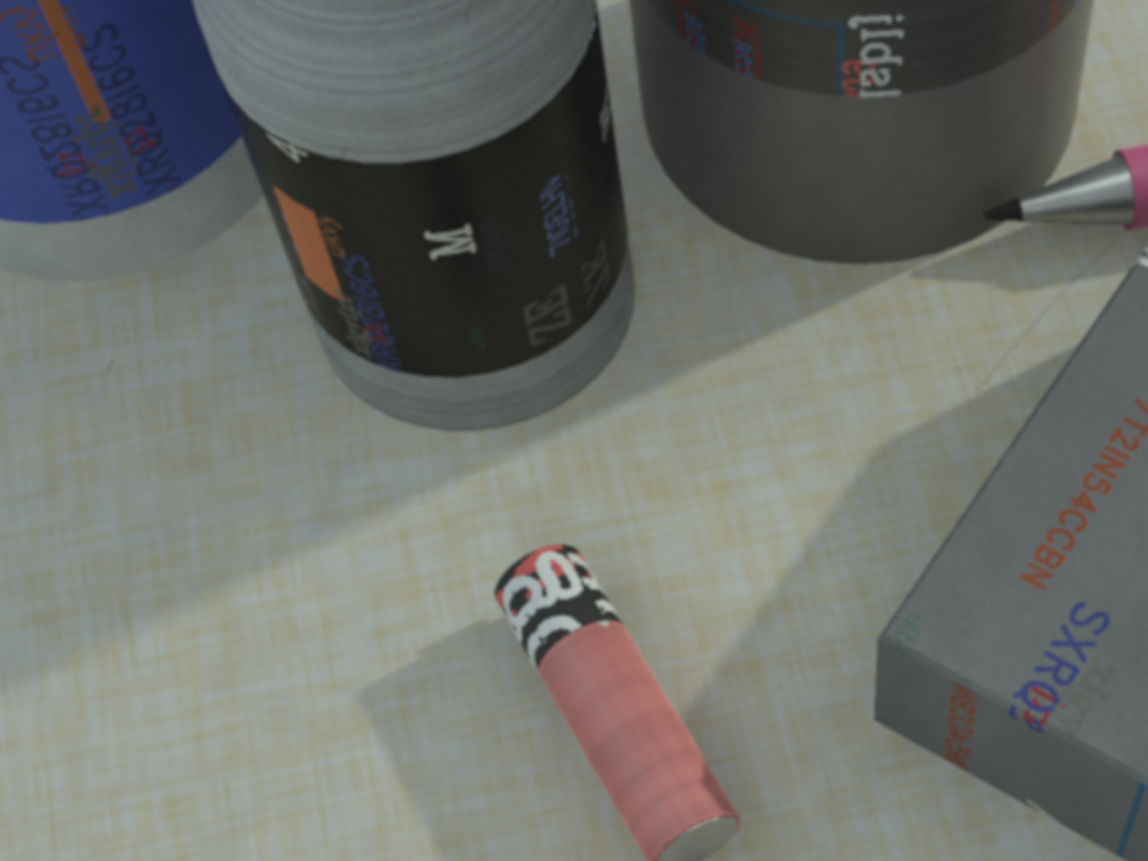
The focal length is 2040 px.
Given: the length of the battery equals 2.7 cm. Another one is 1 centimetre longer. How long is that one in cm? It works out to 3.7 centimetres.
